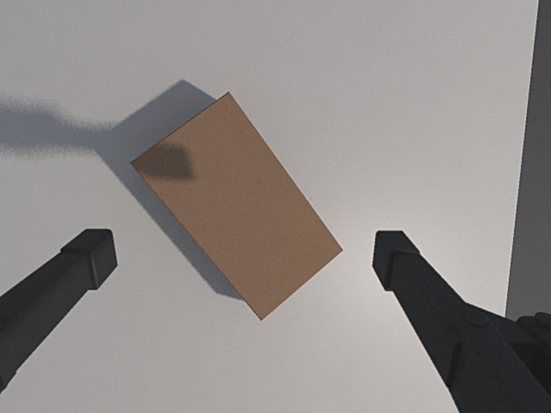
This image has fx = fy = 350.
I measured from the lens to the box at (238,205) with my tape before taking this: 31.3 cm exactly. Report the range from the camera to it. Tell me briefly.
No need to estimate: it's 31.3 cm.

